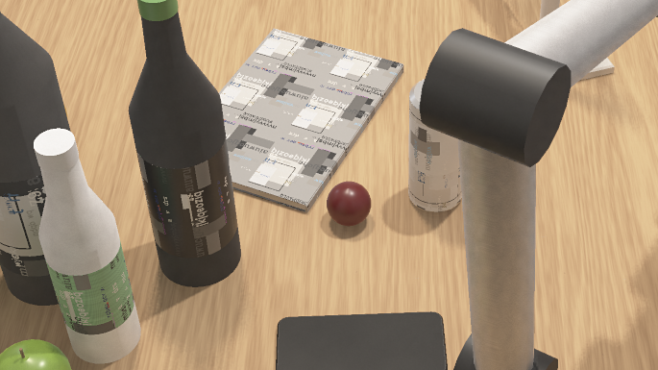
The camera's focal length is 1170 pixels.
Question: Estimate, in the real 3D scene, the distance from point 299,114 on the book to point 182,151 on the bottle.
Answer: It's about 28.4 centimetres.

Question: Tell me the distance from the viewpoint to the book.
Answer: Roughly 122.3 centimetres from the viewpoint.

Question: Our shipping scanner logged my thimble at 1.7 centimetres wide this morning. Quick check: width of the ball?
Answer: The ball: about 4.2 centimetres.

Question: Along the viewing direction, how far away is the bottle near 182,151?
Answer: Roughly 95 centimetres.

